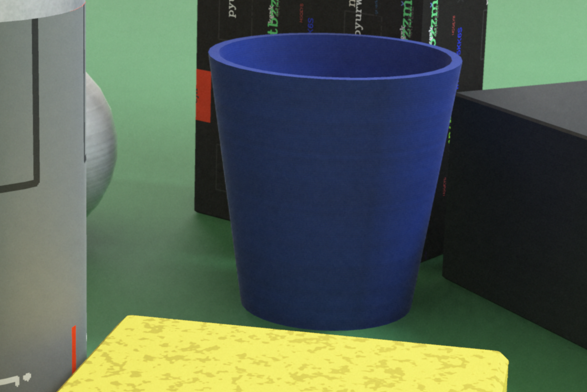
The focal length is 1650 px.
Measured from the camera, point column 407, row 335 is 48cm away.
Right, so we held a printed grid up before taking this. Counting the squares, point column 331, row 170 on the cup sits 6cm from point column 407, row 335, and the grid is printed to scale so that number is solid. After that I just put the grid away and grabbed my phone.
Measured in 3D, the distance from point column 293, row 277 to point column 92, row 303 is 7cm.
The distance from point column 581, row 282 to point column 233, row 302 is 11cm.
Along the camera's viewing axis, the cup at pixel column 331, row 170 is 49cm out.
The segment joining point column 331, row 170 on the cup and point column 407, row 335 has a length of 6cm.
